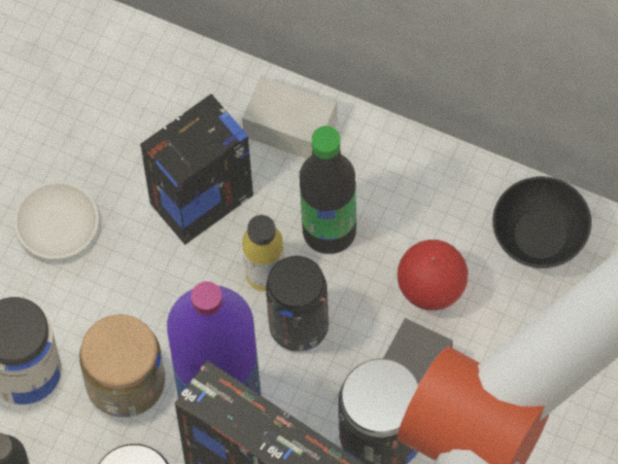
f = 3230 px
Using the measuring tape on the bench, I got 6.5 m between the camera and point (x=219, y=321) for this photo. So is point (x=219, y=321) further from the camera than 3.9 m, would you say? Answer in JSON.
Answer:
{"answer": true}
